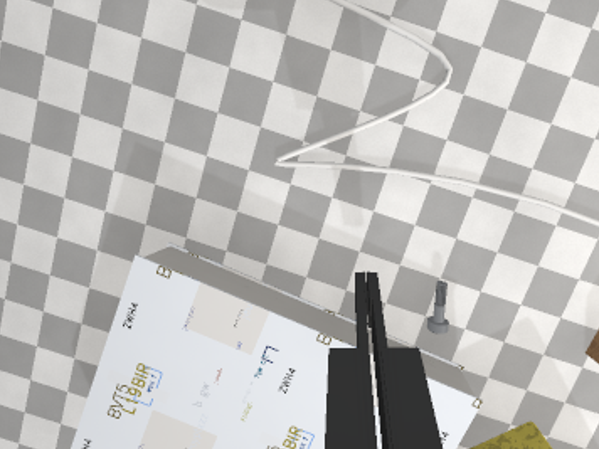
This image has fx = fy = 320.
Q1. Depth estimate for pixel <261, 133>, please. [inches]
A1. 6.9

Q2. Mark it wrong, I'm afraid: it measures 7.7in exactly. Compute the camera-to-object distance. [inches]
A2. 7.7

